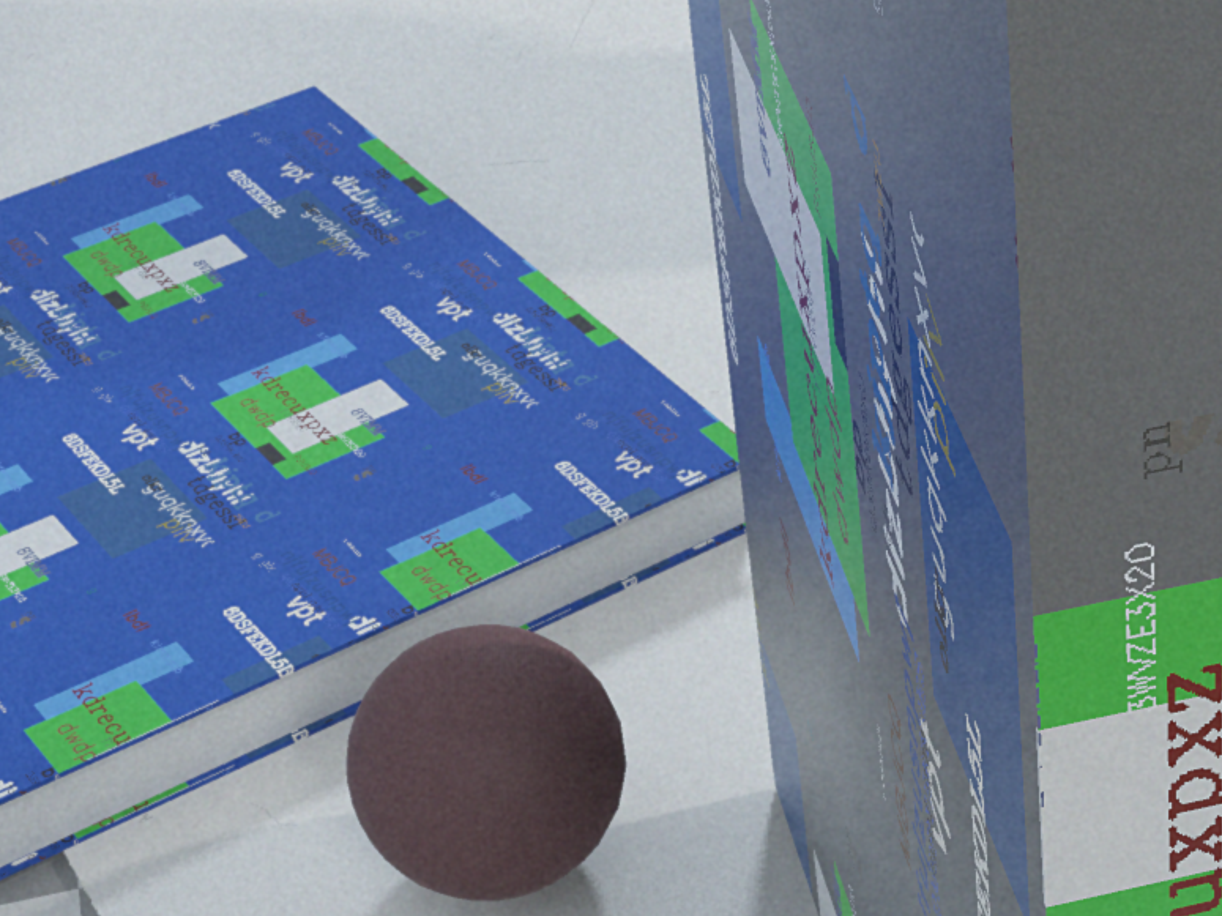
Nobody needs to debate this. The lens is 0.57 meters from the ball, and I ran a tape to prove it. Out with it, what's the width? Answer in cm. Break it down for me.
Distance ≈ 57.0 cm (your figure)
Edges: (387, 862), (584, 664)
Size in the image = √((584 − 387)² + (862 − 664)²) = 279 px
Focal length ≈ 3300 px
True size = distance × size in the image ÷ focal length = 57.0 × 279 ÷ 3300 = 4.8 cm
